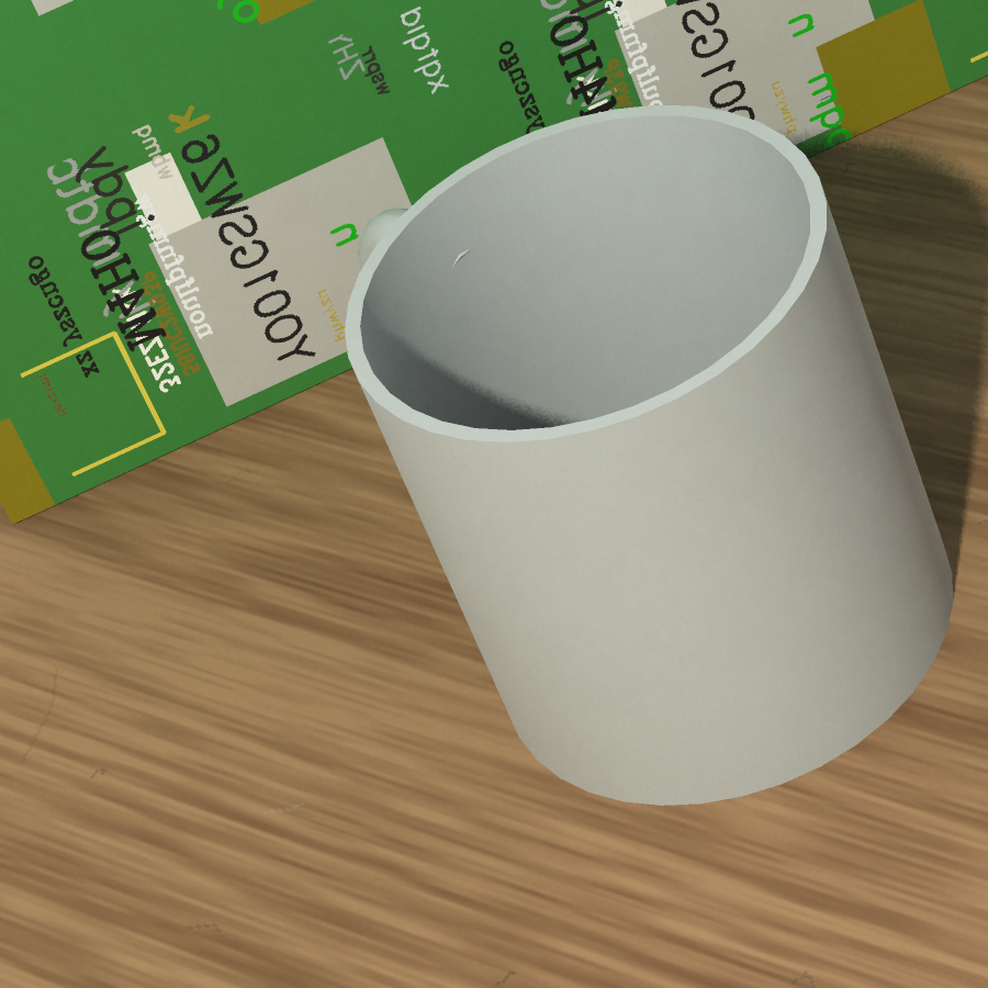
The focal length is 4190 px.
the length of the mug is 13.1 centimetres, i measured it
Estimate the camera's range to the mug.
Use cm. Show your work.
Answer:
Real size = 13.1 cm, as given
Edge pixels: (524, 135), (807, 771)
Size in the image = √((807 - 524)² + (771 - 135)²) = 696 px
Distance from the camera = focal length × real size / size in the image = 4190 × 13.1 / 696 = 78.9 cm
